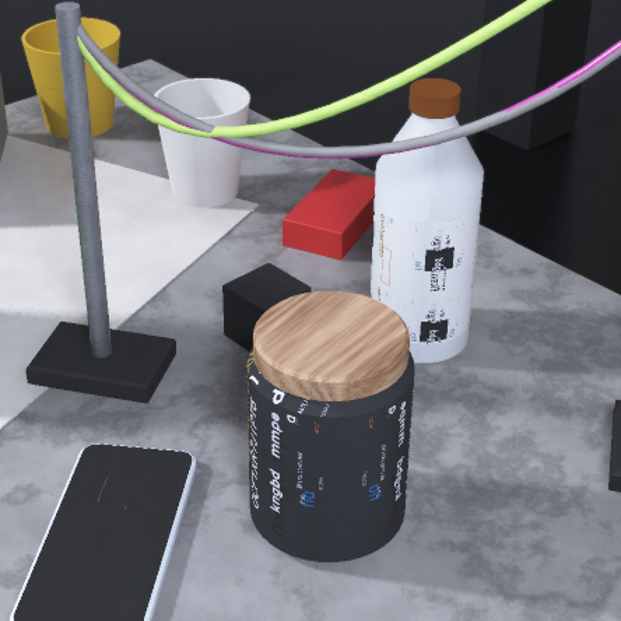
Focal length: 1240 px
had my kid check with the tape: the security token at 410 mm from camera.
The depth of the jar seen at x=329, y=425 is 601 mm.
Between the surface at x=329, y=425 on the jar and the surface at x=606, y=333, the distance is 304 mm.
